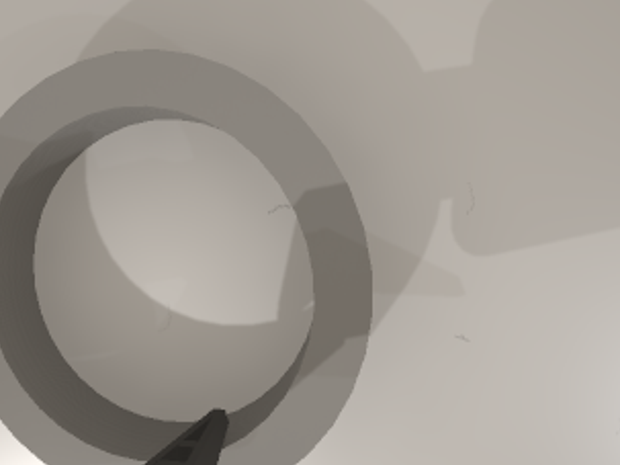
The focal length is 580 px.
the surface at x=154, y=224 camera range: 14.2 centimeters
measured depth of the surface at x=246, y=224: 14.1 centimeters
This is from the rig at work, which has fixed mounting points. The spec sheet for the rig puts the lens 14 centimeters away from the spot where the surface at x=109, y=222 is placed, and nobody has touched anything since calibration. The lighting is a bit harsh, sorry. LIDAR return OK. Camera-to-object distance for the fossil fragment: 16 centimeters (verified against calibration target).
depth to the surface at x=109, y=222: 14 centimeters
